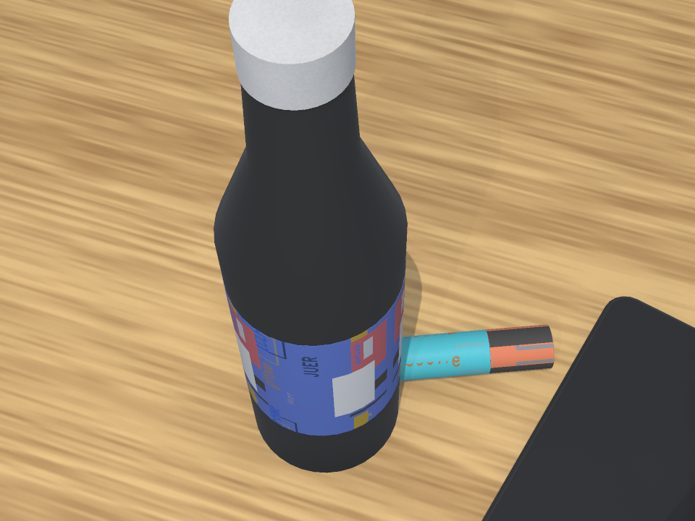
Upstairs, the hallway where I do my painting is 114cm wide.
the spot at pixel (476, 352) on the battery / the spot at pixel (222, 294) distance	12cm
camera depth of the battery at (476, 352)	45cm
